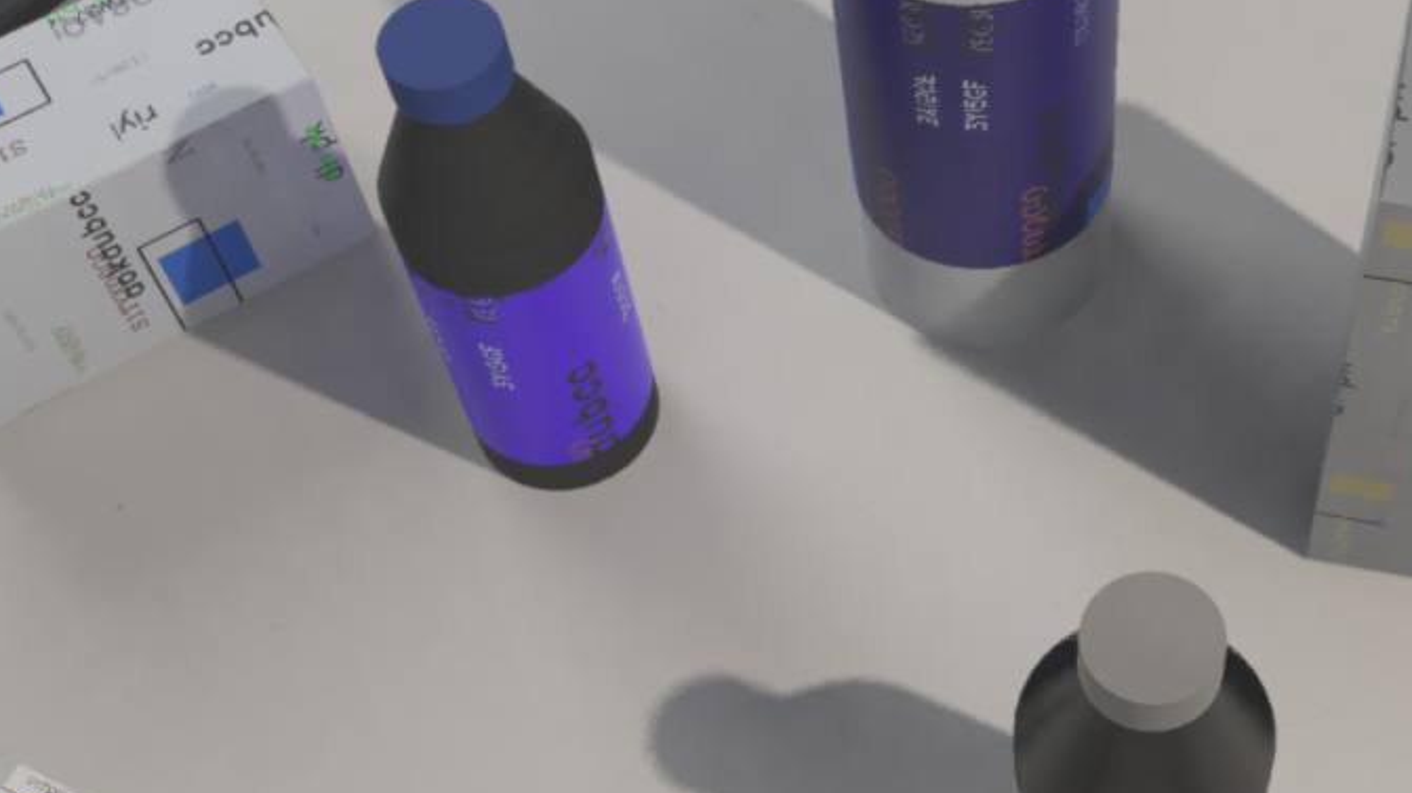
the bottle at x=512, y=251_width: 5.2 centimeters.
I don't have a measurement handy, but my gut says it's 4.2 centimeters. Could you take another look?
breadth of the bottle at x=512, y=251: 5.2 centimeters.
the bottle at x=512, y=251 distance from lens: 56.4 centimeters.
